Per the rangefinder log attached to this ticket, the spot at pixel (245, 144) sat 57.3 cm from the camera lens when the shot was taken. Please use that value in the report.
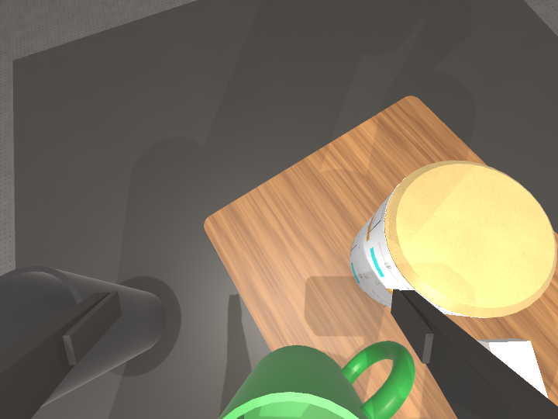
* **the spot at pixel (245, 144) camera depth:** 57.3 cm
